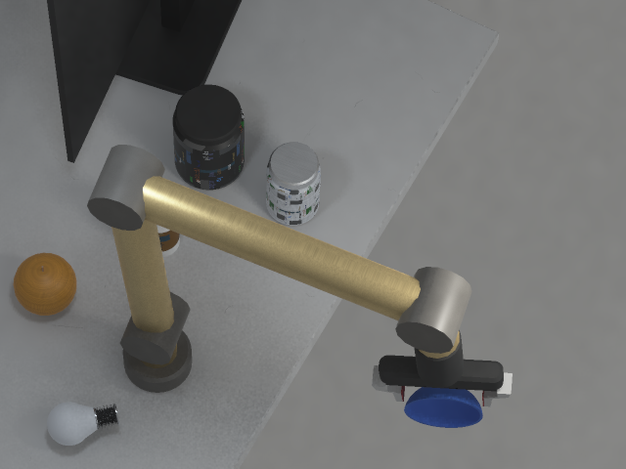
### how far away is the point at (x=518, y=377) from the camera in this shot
3.81 m

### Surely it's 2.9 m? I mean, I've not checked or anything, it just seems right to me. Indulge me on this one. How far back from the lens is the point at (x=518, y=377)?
3.81 m

